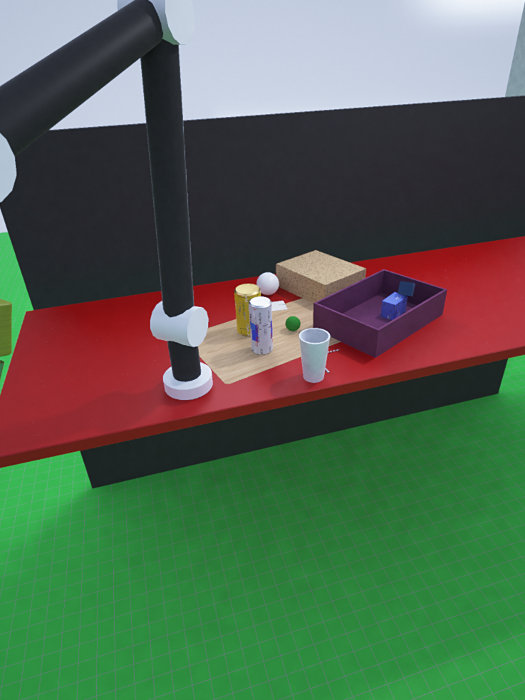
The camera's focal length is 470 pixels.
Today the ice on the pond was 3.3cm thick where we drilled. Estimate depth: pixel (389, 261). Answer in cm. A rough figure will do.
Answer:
~160cm
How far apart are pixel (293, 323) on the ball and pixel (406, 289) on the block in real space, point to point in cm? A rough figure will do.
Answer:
~32cm
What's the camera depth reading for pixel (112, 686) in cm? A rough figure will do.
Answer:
~136cm
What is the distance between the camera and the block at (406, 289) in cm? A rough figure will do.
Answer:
~124cm
